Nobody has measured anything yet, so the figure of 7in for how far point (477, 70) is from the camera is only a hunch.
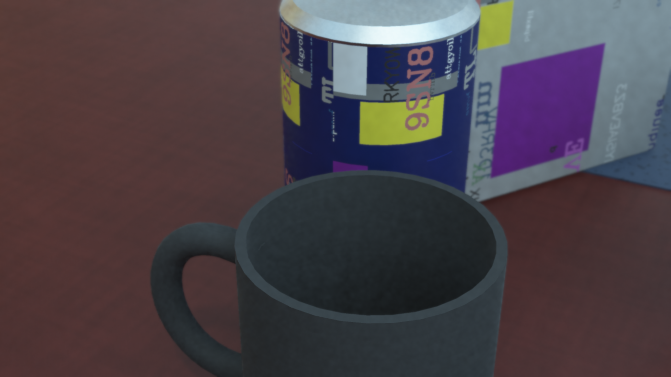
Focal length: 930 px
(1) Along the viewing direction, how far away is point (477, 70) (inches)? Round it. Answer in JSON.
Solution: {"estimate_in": 15}
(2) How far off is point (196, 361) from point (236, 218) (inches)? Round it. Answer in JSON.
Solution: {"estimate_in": 5}
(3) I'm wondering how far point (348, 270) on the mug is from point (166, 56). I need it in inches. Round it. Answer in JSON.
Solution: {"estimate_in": 12}
